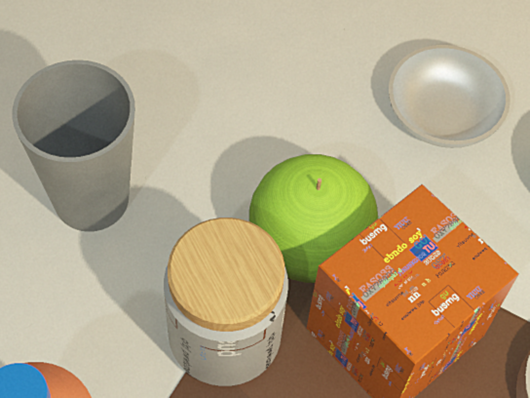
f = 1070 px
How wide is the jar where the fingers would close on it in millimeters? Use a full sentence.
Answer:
Width-wise, the jar comes in at 68 mm.
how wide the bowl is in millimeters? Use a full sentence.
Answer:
The physical width of the bowl comes out to 84 mm.
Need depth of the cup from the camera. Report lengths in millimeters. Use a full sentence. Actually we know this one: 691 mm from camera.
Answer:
Relative to the camera, the cup sits at a depth of 691 mm.
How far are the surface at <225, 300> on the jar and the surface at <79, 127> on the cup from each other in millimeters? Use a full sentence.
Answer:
From the surface at <225, 300> on the jar to the surface at <79, 127> on the cup it is 179 mm.
